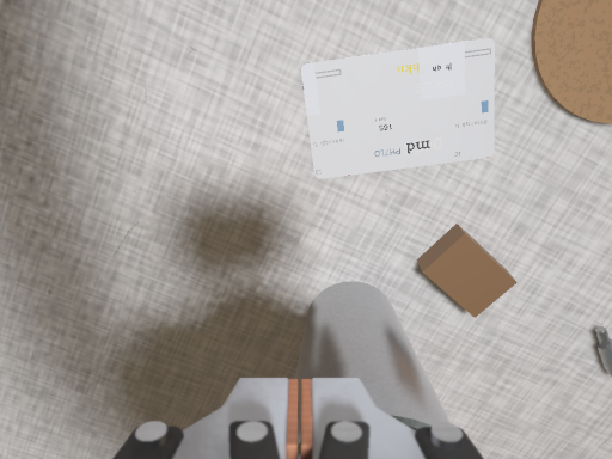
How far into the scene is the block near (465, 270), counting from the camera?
About 9.7 in.
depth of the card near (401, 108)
About 9 in.
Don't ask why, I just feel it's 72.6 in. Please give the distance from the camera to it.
About 9 in.
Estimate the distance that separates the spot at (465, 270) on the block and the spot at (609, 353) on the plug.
About 3.9 in.
